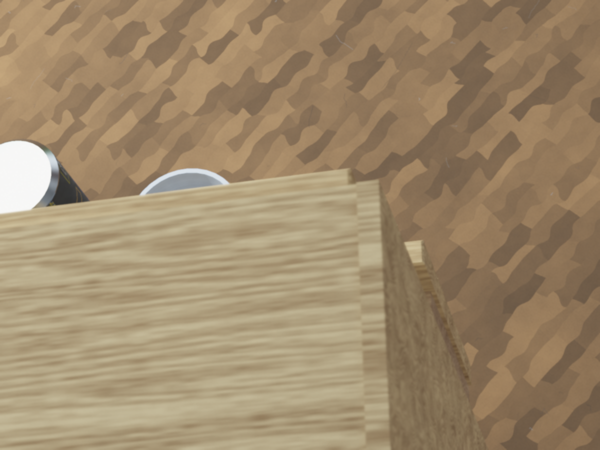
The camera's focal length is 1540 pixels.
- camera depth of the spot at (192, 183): 1033 mm
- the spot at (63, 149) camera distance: 1160 mm
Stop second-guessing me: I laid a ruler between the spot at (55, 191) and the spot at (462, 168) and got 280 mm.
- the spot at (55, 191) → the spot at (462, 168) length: 280 mm
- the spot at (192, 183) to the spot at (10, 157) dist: 120 mm
